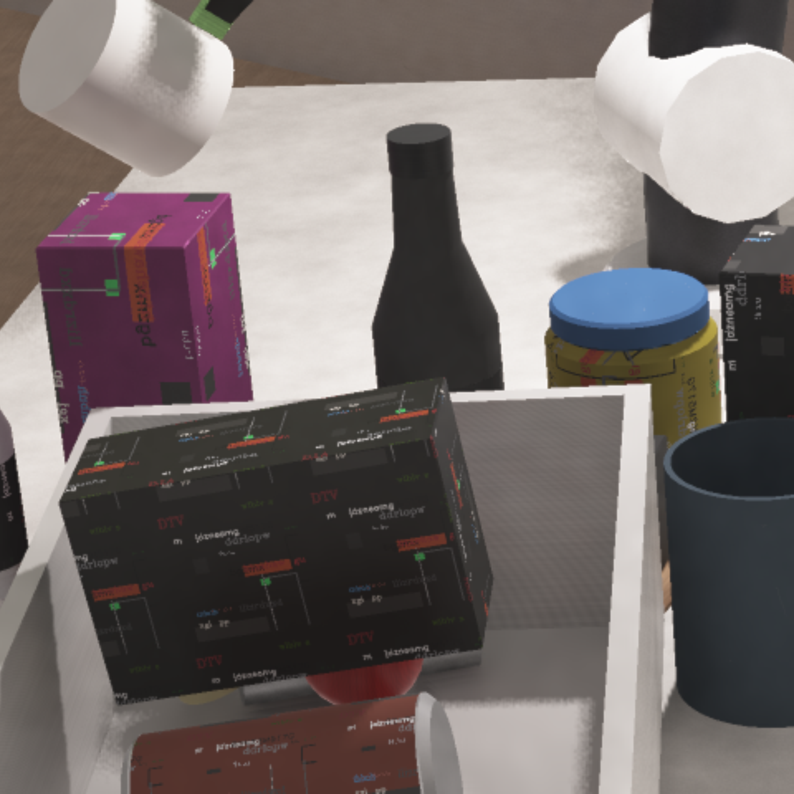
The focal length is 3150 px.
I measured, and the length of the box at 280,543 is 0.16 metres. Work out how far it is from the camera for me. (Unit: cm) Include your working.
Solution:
True size = 16.0 cm (your figure)
Edges: (82, 579), (478, 510)
Size in pixels = sqrt((478 - 82)**2 + (579 - 510)**2) = 402 px
Depth = focal length * true size / size in pixels = 3150 * 16.0 / 402 = 125.4 cm
